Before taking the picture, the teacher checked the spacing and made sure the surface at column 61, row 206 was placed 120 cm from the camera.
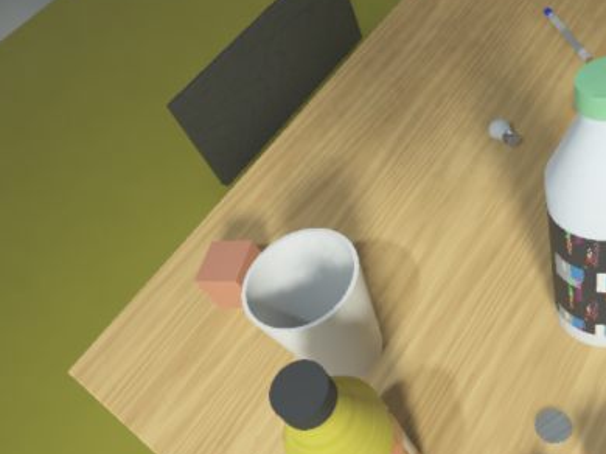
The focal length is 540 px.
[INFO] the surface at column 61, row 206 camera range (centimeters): 120
